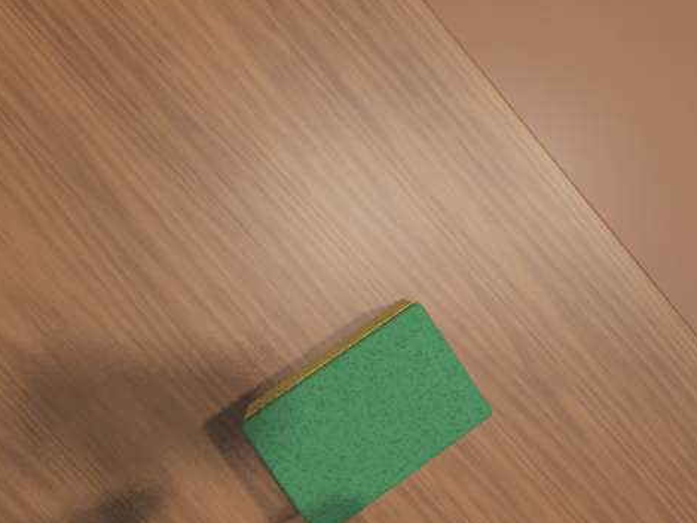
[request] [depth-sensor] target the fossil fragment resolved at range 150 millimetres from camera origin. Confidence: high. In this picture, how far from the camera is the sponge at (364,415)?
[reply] 254 millimetres.
